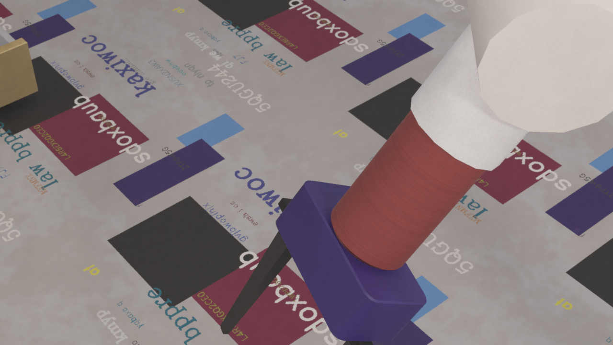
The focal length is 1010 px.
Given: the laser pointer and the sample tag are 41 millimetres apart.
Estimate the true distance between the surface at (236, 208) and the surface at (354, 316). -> about 546 millimetres
